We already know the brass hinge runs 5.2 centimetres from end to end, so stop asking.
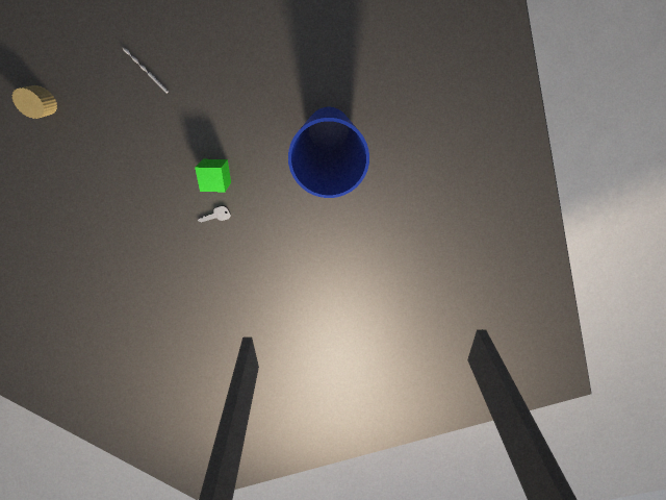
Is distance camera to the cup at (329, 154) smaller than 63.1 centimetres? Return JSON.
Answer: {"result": true}
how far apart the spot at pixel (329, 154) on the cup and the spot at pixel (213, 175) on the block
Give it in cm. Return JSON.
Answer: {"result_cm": 14.2}
